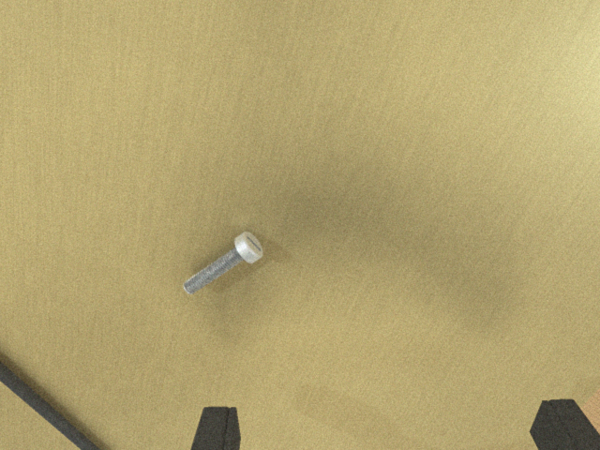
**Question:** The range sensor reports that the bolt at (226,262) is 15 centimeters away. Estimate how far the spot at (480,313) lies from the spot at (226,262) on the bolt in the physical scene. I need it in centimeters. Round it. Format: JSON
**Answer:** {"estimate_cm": 10}

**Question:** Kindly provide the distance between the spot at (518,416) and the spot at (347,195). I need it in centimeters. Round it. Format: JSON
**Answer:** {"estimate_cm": 15}

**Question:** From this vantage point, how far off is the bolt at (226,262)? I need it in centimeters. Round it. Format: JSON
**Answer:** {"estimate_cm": 15}

